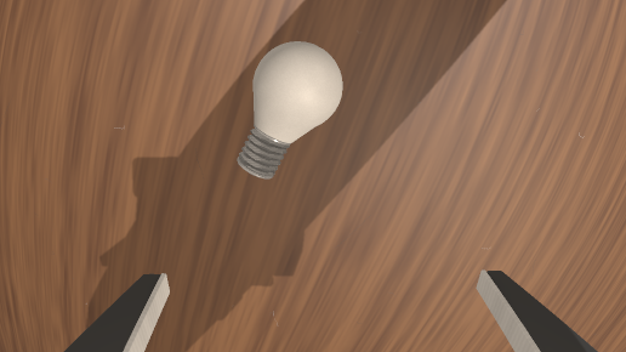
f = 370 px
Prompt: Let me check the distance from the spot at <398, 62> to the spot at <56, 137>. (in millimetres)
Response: approx. 260 mm

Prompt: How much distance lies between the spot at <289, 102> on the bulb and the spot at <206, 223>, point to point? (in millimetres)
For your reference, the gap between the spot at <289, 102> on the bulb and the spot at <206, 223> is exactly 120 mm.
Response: 120 mm

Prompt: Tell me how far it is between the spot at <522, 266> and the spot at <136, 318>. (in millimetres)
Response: approx. 303 mm

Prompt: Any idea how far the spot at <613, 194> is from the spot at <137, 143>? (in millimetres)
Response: approx. 389 mm

